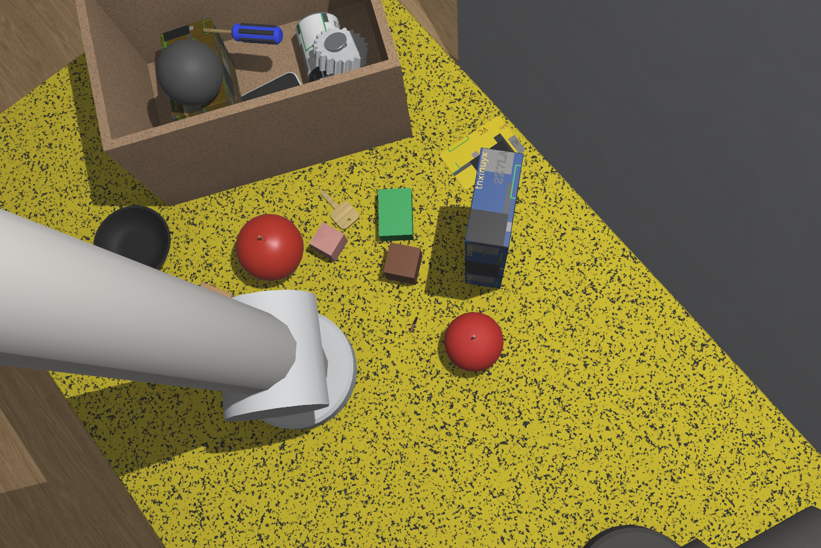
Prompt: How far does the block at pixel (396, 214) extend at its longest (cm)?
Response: 6

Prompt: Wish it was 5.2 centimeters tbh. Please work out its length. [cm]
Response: 6

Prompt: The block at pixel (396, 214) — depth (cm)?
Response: 85.4

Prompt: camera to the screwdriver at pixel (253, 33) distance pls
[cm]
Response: 83.5

